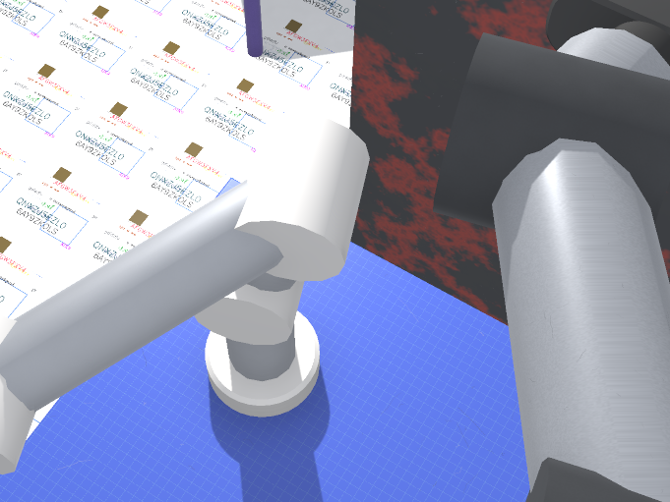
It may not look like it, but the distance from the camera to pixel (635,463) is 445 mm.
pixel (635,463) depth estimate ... 445 mm
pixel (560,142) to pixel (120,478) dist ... 548 mm
